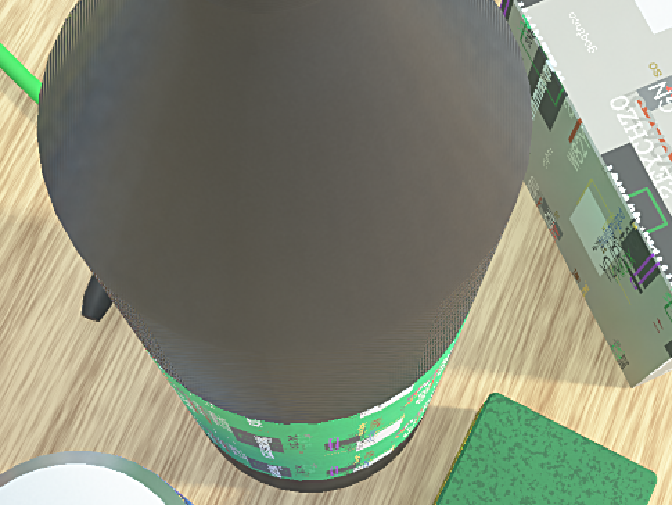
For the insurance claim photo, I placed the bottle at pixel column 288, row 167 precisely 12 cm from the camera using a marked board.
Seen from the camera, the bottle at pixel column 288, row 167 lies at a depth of 12 cm.
